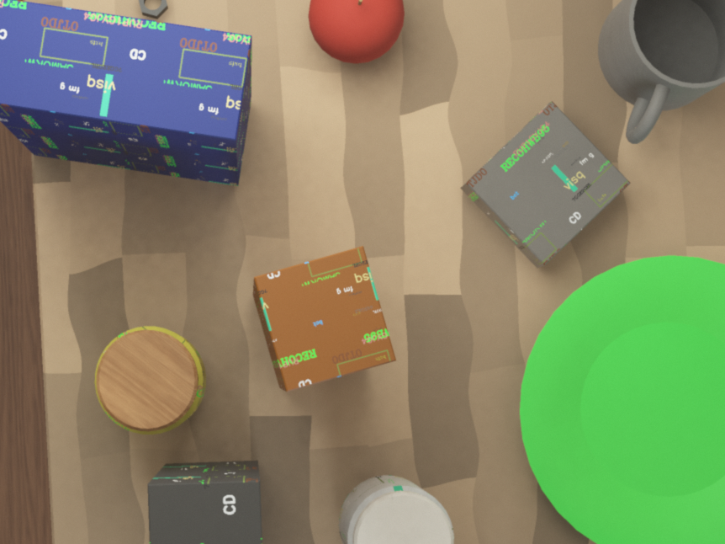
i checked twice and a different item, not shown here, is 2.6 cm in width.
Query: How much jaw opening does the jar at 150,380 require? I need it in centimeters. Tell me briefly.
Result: 7.1 centimeters, roughly.
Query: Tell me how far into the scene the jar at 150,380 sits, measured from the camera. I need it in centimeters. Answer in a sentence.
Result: The depth is 94.2 centimeters.
